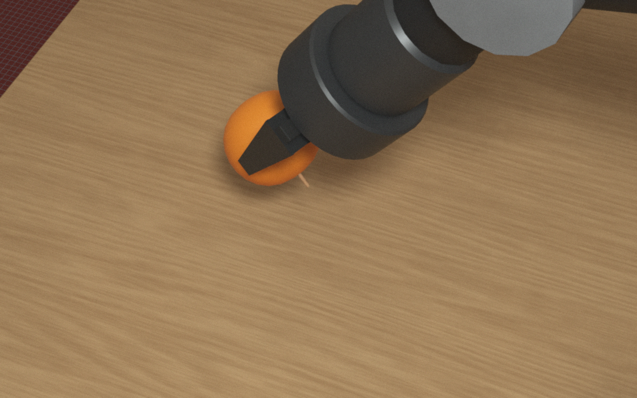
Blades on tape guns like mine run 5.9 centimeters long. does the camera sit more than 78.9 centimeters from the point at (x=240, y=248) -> No
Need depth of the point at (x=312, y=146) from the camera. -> ~60.2 centimeters
